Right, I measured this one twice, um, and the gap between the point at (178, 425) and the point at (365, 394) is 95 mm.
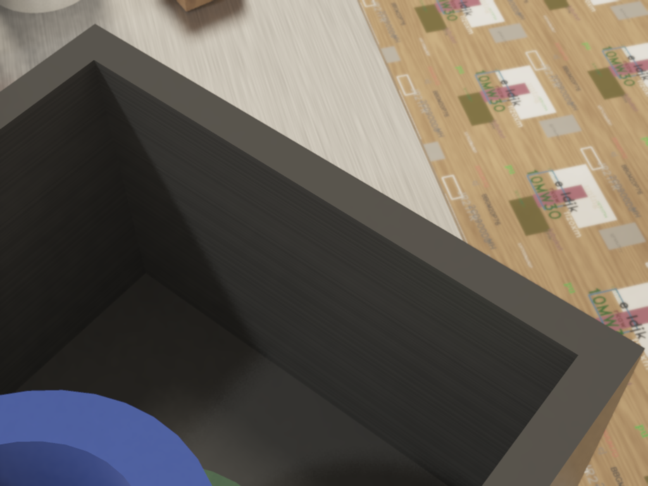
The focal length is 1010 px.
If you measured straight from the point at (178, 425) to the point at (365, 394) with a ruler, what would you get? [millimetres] 95 millimeters
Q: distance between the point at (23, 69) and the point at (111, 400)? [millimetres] approx. 356 millimeters
